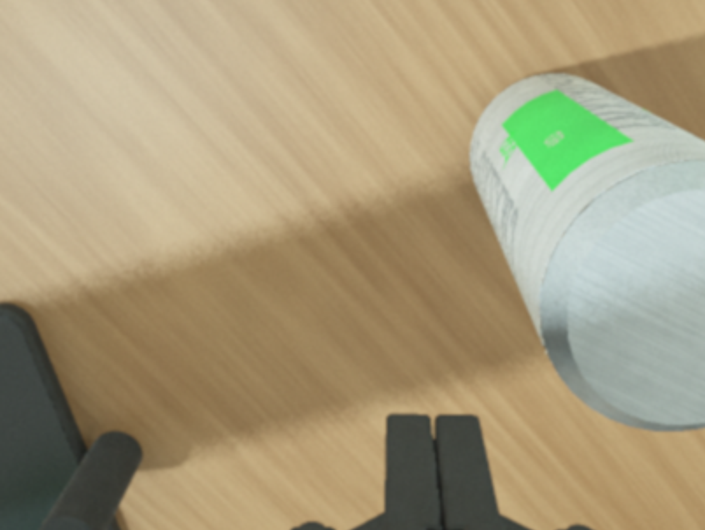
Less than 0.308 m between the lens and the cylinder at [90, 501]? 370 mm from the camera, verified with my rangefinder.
no
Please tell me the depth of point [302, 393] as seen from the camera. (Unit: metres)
0.41 m
